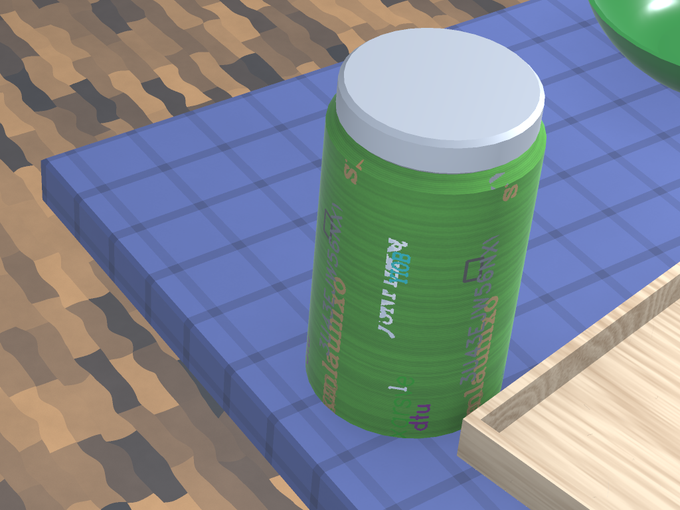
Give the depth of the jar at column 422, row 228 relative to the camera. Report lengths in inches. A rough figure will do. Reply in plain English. The camera sees the jar at column 422, row 228 at a depth of 25 inches.
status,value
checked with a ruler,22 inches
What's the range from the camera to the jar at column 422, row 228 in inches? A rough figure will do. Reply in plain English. The distance from the camera to the jar at column 422, row 228 is 22 inches.
